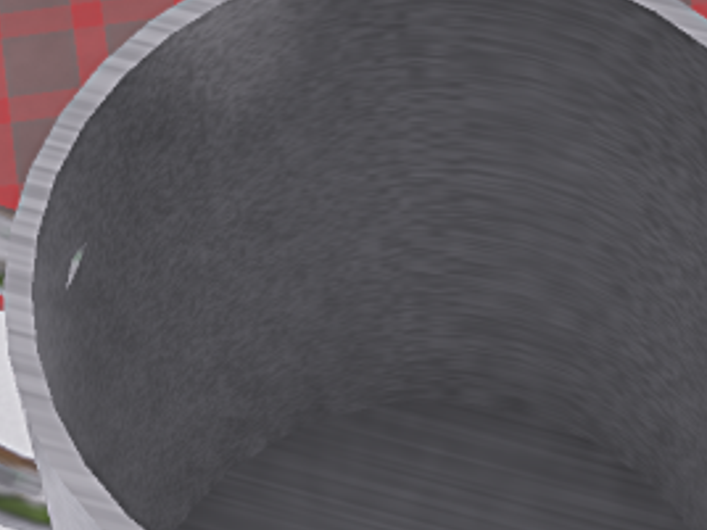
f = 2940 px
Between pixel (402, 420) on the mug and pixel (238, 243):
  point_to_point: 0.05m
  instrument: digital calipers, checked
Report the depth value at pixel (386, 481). It's 0.35m away.
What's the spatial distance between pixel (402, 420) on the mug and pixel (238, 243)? 0.05m
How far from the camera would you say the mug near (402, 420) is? Depth: 0.36m.
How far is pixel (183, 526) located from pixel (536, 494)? I get 0.04m.
